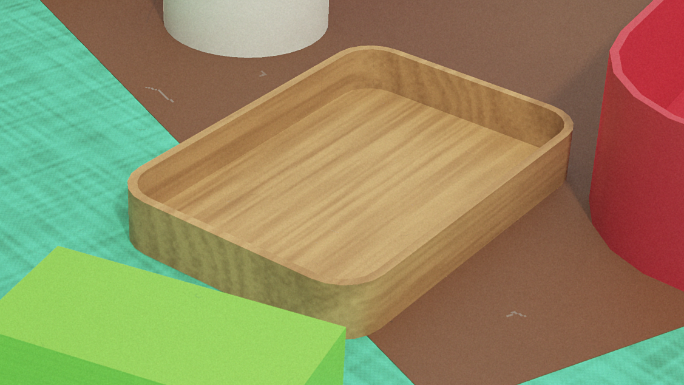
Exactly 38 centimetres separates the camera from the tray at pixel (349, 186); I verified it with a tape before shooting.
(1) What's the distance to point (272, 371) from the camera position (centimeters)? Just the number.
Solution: 27.1
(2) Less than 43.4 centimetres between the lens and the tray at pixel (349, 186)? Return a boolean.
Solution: true
